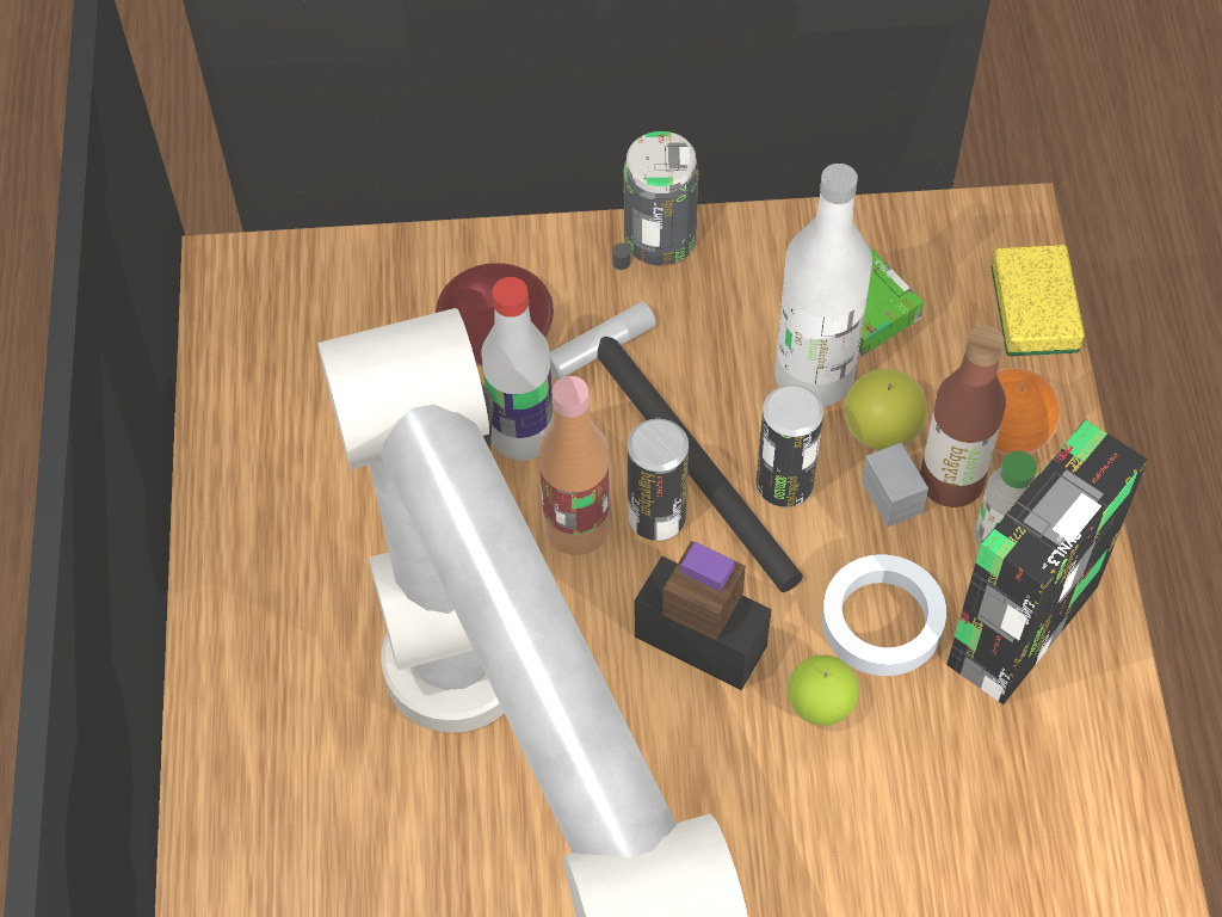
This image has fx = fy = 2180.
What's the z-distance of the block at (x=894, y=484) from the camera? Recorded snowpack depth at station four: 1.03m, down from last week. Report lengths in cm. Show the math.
Physical size ≈ 5.1 cm
Opposite edges: (870, 497), (918, 470)
Apparent size = √((918 - 870)² + (497 - 470)²) = 55 px
Depth = focal length × physical size / apparent size = 2180 × 5.1 / 55 = 202.1 cm
